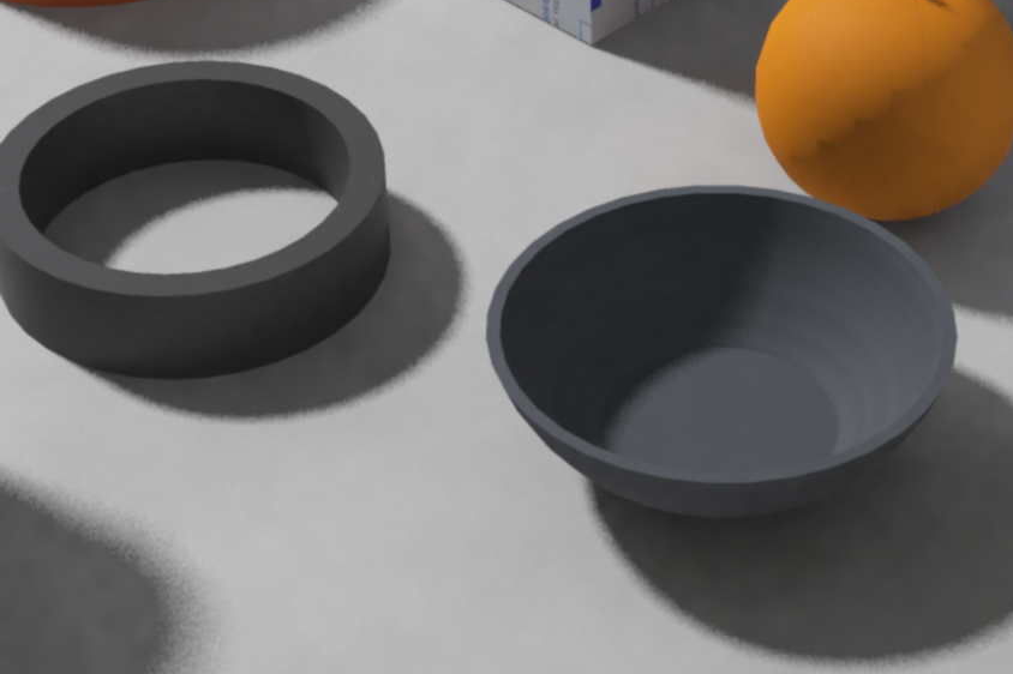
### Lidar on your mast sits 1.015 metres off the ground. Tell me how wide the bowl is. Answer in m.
Roughly 0.099 metres

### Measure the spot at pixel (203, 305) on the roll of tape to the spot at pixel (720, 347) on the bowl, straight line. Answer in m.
Roughly 0.116 metres

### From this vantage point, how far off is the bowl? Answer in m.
Roughly 0.678 metres

